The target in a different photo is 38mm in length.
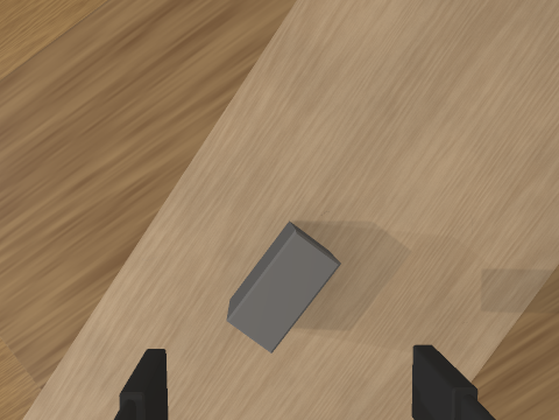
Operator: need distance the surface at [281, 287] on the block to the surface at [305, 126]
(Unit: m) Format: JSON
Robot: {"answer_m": 0.093}
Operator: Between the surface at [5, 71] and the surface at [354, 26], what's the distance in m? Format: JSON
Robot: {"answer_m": 0.899}
